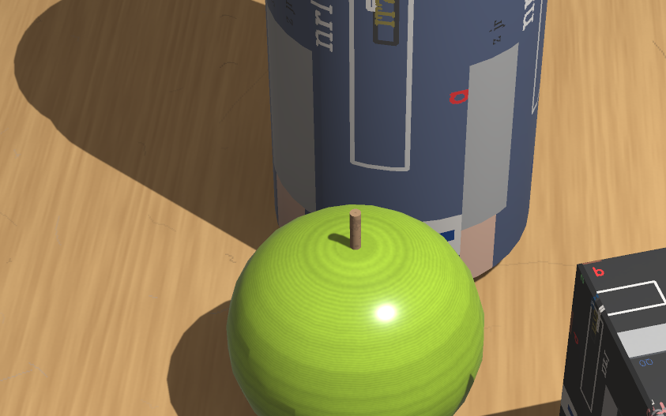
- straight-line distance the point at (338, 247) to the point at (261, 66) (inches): 5.8
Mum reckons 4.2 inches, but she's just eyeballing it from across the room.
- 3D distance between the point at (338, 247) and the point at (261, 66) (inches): 5.8
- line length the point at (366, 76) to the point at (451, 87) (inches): 0.8
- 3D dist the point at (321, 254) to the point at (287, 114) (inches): 2.1
